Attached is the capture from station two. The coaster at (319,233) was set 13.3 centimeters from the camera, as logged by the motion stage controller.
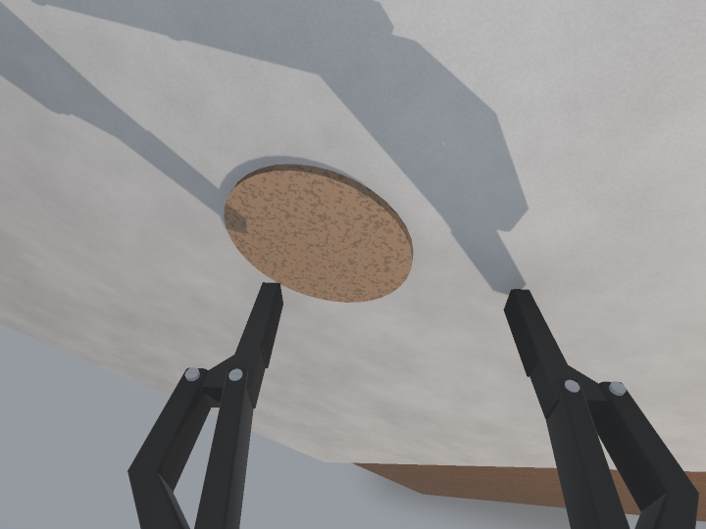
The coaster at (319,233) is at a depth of 13.3 centimeters.
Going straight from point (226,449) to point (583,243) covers 10.9 centimeters.
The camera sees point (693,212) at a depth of 9.6 centimeters.
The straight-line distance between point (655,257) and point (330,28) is 10.5 centimeters.
